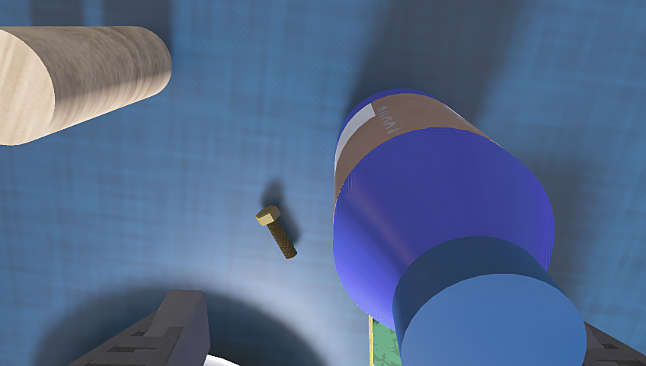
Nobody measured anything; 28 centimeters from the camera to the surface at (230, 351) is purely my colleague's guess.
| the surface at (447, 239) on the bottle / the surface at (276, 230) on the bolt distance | 12 centimeters |
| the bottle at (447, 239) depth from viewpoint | 8 centimeters |
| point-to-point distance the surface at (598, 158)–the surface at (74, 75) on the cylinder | 20 centimeters |
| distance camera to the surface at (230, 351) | 23 centimeters |
